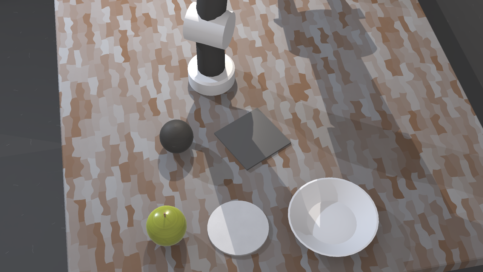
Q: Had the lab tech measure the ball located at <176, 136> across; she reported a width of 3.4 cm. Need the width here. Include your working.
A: Physical size ~ 3.4 cm (as stated)
There's nothing to calculate: the width is 3.4 cm.
